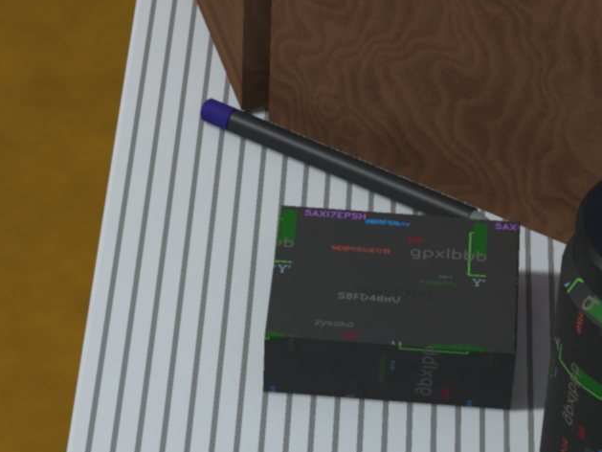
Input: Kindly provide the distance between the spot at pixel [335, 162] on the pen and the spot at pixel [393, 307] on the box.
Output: 11.1cm.
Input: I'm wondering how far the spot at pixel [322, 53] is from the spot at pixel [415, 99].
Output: 4.2cm.
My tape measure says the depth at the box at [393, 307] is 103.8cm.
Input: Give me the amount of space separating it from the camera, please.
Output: 103.8cm.
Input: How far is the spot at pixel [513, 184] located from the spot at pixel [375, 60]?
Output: 7cm.
